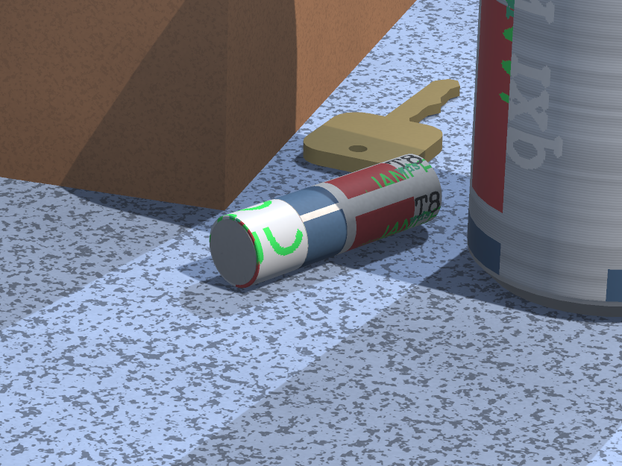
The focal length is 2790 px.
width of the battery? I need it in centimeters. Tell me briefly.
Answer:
The true width of the battery is 1.4 cm.
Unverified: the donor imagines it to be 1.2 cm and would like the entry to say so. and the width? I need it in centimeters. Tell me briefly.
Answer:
The true width of the battery is 1.4 cm.
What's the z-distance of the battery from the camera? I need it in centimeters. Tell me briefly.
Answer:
The battery is at a depth of 53.5 cm.
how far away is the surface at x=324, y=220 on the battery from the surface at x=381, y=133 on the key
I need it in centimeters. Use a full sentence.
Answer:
The vector from the surface at x=381, y=133 on the key to the surface at x=324, y=220 on the battery has a length of 6.7 cm.
